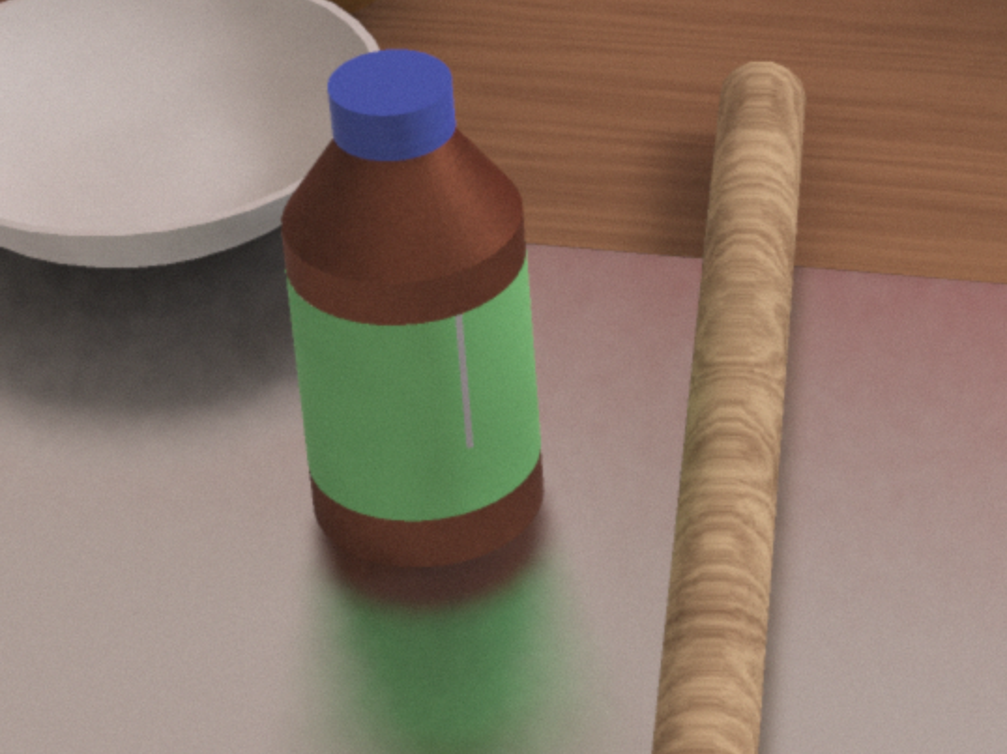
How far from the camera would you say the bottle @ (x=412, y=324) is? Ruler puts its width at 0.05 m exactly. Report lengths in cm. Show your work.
Physical size ≈ 5.0 cm (your figure)
Edge pixels: (293, 320), (529, 295)
Size in pixels = √((529 − 293)² + (320 − 295)²) = 237 px
Focal length ≈ 4260 px
Depth = focal length × physical size / size in pixels = 4260 × 5.0 / 237 = 89.9 cm
